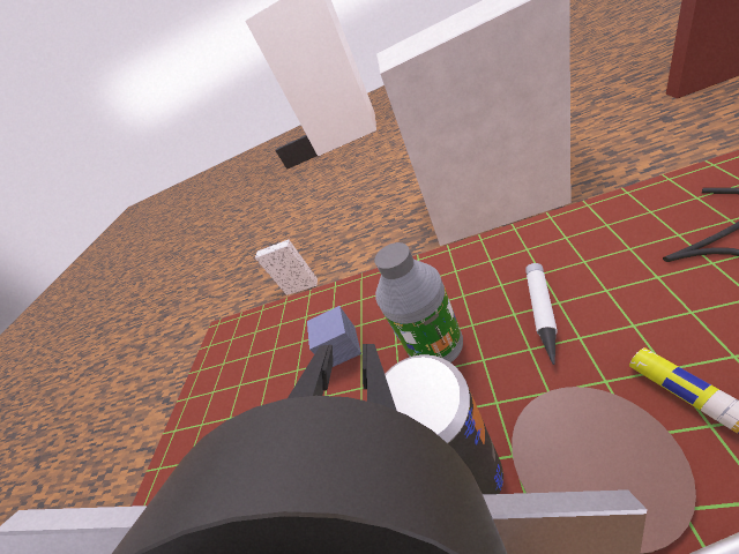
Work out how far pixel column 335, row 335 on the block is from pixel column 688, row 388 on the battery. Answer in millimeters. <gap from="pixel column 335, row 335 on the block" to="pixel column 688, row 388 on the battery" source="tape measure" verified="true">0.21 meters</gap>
210 millimeters
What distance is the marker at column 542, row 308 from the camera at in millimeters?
~227 millimeters
